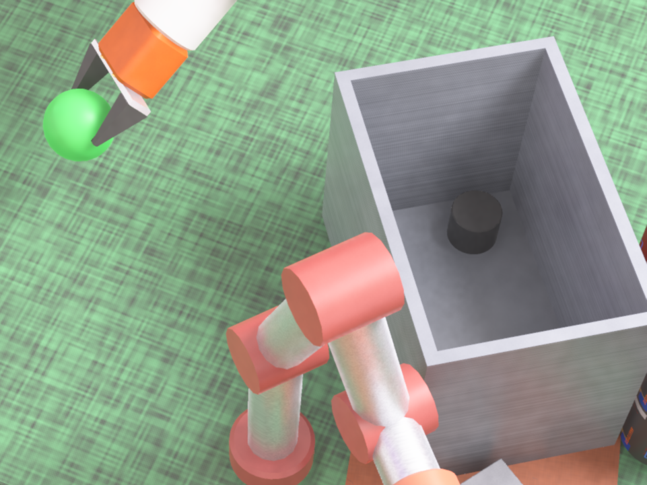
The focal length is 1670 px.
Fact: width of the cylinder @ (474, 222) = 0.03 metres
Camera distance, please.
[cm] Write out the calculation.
Physical span ≈ 3.0 cm (your figure)
Edge pixels: (450, 216), (499, 228)
Span in pixels = √((499 − 450)² + (228 − 216)²) = 50 px
Distance = focal length × physical span / span in pixels = 1670 × 3.0 / 50 = 100.2 cm
